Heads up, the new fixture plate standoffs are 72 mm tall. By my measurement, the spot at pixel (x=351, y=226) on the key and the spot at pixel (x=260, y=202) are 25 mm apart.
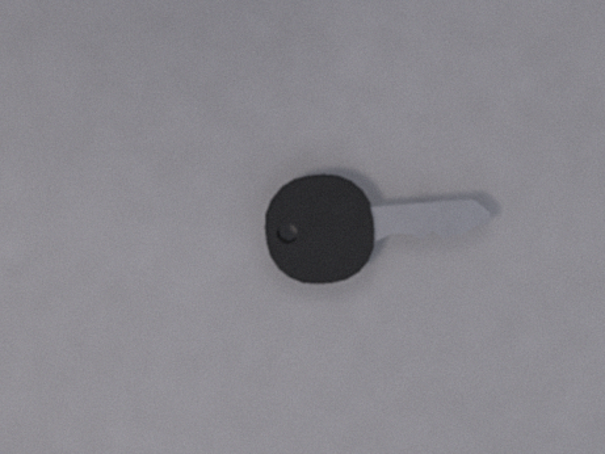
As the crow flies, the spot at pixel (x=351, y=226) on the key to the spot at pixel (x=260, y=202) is 25 mm.
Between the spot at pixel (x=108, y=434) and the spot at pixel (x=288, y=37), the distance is 121 mm.
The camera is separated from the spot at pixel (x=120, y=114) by 235 mm.
